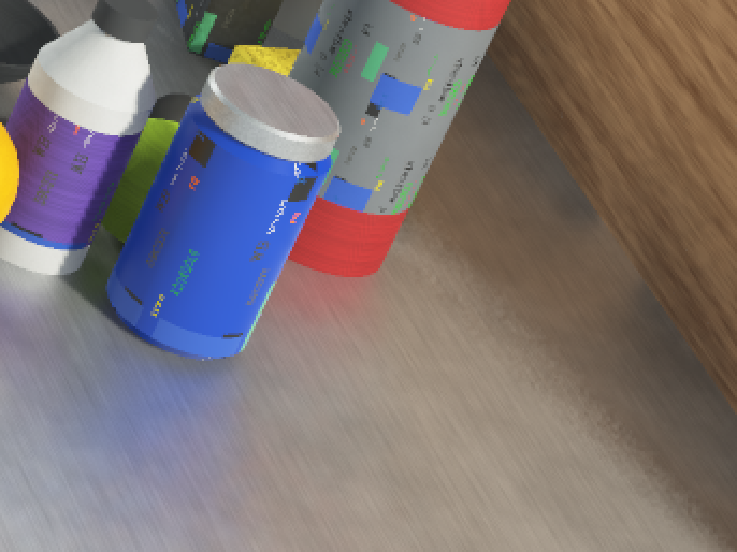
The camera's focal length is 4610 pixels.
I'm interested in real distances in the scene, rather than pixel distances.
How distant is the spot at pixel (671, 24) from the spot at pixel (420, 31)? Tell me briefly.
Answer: Approximately 29 cm.
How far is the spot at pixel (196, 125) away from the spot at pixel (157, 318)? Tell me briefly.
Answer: Roughly 10 cm in a straight line.
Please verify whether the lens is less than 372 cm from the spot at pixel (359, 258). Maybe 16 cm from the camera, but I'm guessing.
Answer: yes
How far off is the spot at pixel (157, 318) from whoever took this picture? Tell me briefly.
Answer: Depth: 226 cm.
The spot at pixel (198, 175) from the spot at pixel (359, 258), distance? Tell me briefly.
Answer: Around 21 cm, point to point.
